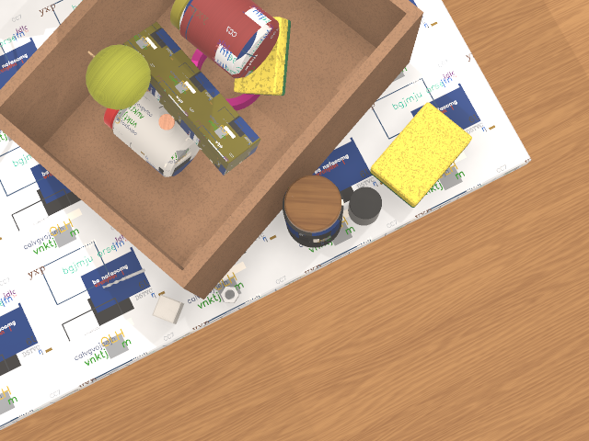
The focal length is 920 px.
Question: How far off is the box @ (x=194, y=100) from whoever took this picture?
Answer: 105.7cm

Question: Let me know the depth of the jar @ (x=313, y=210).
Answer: 101.9cm

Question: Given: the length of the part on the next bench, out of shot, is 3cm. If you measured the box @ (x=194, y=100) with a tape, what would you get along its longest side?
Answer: 19.2cm

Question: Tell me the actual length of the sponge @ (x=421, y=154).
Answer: 11.5cm

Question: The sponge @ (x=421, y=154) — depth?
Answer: 112.9cm

